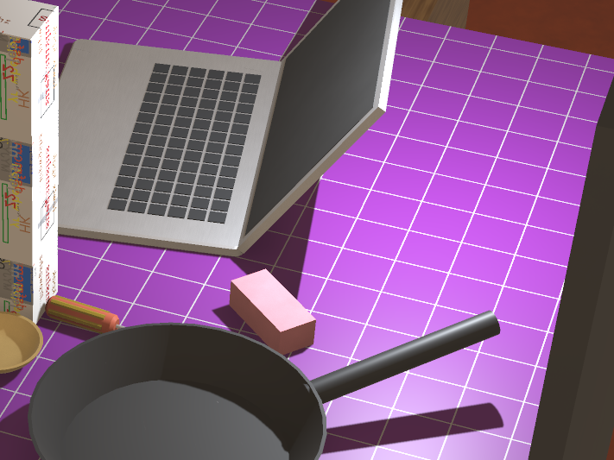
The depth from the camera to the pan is 1.7m.
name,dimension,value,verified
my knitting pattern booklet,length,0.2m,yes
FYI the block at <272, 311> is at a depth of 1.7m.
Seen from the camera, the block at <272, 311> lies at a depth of 1.7m.
